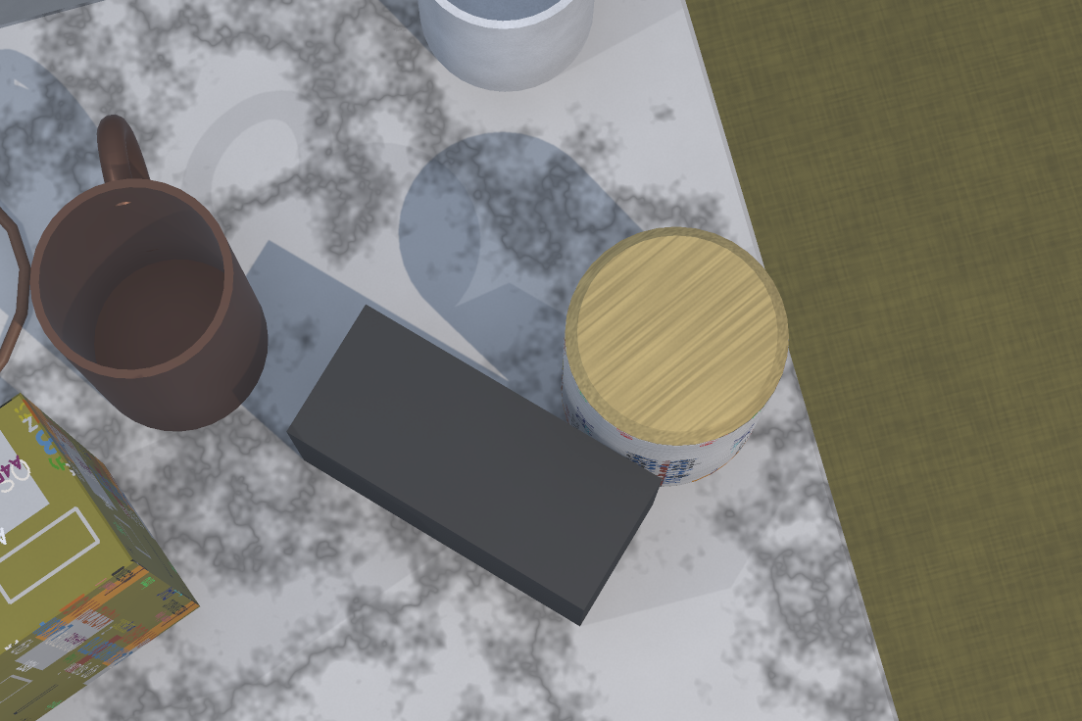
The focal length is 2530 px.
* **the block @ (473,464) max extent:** 4.8 inches
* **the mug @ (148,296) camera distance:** 37.7 inches
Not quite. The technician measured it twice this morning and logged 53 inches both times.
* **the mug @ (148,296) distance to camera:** 53 inches
